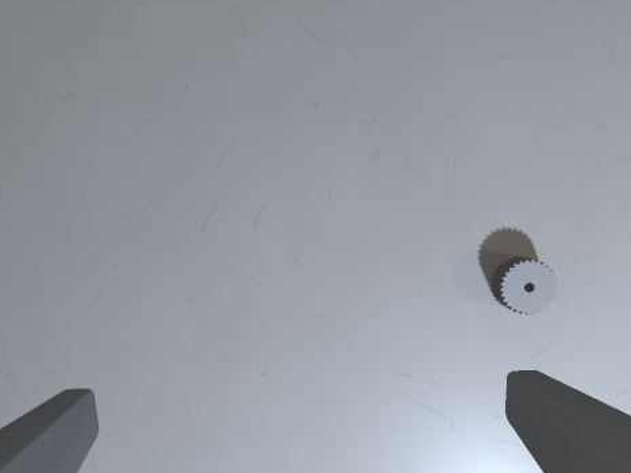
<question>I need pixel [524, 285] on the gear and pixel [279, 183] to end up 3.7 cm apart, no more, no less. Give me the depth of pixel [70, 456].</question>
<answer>10.2 cm</answer>
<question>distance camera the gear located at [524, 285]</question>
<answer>30.1 cm</answer>
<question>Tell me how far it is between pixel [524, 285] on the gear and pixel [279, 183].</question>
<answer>17 cm</answer>
